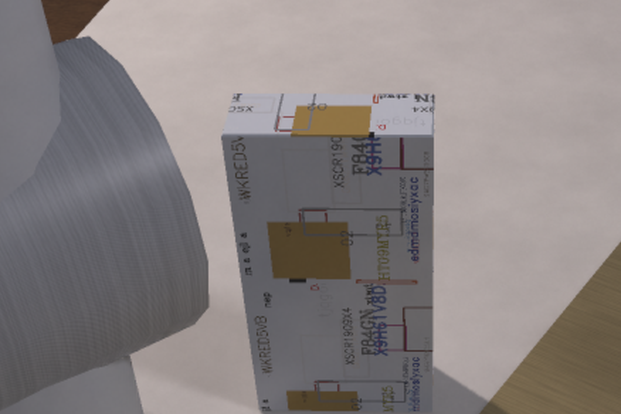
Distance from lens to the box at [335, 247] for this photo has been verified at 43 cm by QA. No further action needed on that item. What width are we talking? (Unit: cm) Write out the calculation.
Distance from the camera = 43.0 cm (given)
Endpoints: (237, 253), (433, 253)
Size in pixels = 433 - 237 = 196 px
Focal length ≈ 1100 px
True size = distance from the camera × size in pixels / focal length = 43.0 × 196 / 1100 = 7.7 cm
